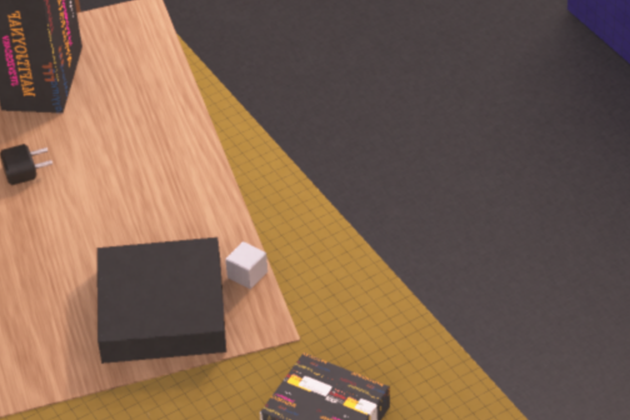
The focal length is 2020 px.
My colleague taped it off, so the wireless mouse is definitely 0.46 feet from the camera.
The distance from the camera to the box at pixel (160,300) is 6 feet.
